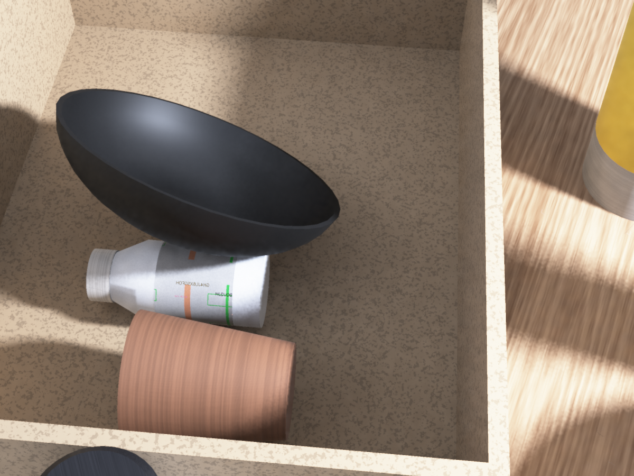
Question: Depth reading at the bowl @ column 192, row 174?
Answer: The depth is 62 cm.

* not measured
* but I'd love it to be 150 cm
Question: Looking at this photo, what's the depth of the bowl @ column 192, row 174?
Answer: 62 cm, roughly.

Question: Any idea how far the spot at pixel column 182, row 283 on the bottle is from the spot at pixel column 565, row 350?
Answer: Close to 22.1 cm.

